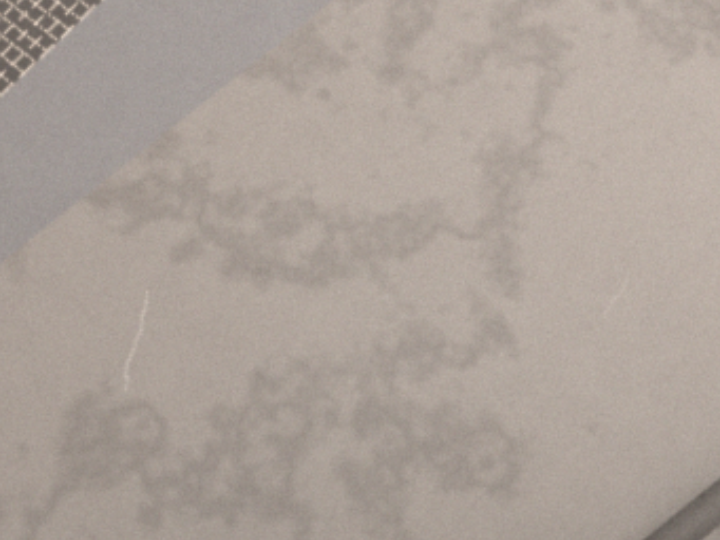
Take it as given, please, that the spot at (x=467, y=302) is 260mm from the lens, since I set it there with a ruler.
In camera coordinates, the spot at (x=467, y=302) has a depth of 260mm.
